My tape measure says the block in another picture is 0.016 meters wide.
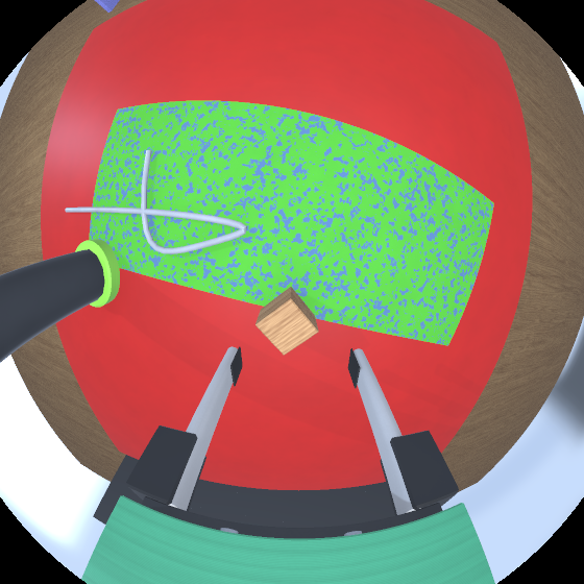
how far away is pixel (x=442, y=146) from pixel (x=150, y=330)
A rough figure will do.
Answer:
approx. 0.43 meters
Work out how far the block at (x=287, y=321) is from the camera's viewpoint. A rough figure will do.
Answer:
approx. 0.19 meters
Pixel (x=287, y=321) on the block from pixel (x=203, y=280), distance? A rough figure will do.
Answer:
approx. 0.1 meters
